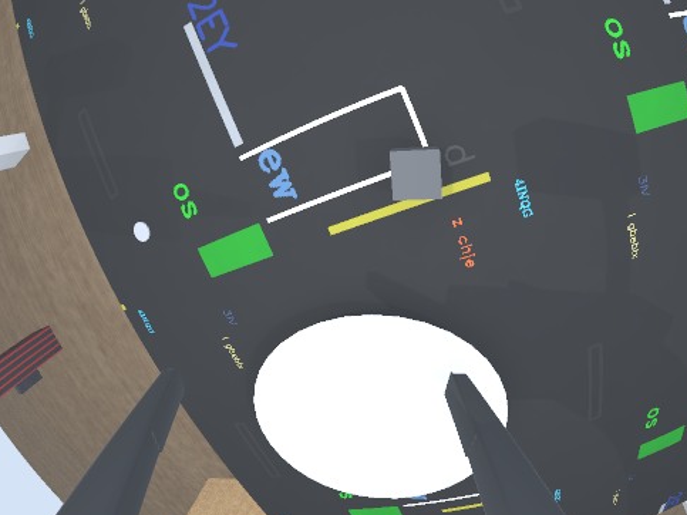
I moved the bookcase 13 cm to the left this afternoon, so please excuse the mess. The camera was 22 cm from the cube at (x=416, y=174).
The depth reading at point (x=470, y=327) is 28 cm.
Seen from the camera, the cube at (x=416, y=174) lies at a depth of 22 cm.
